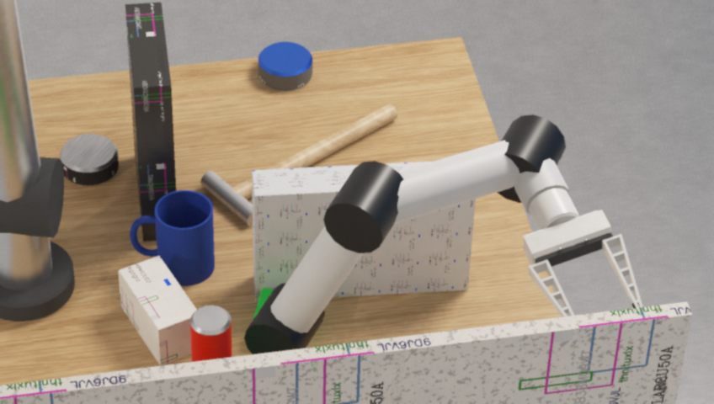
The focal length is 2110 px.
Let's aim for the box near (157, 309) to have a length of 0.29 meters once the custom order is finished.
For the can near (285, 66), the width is 0.08 meters.
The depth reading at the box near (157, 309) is 2.81 meters.
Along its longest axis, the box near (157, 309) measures 0.15 meters.
